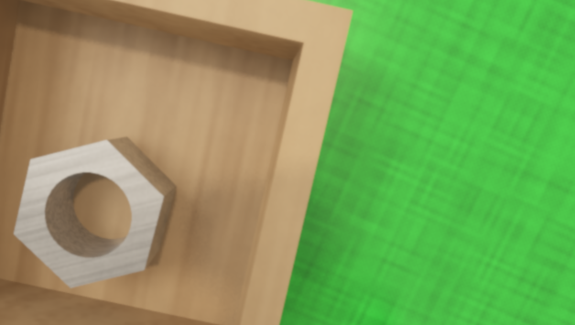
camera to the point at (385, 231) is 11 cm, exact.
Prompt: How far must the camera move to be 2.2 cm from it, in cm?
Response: It works out to 8.8 cm.

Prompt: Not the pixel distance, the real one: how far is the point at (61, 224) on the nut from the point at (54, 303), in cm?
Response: Straight line: 1.8 cm.

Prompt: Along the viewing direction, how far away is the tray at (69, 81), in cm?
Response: Depth: 10 cm.

